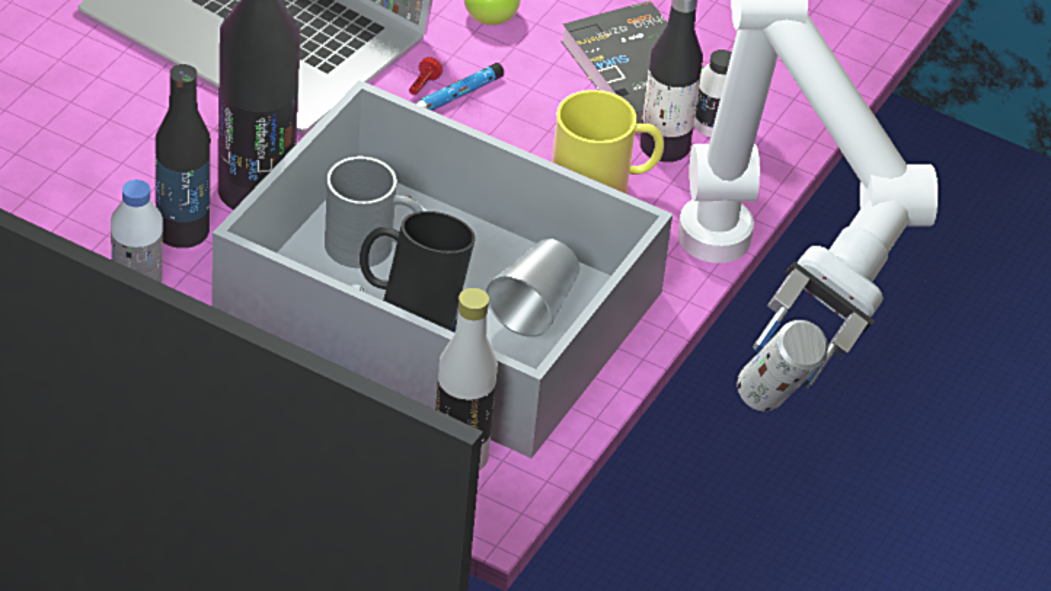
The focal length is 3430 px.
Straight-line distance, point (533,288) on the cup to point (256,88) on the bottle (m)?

Around 0.37 meters, point to point.

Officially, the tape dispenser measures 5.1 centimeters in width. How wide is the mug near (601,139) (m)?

It measures about 0.13 meters.

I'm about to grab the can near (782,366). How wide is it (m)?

Looks like 0.05 meters.

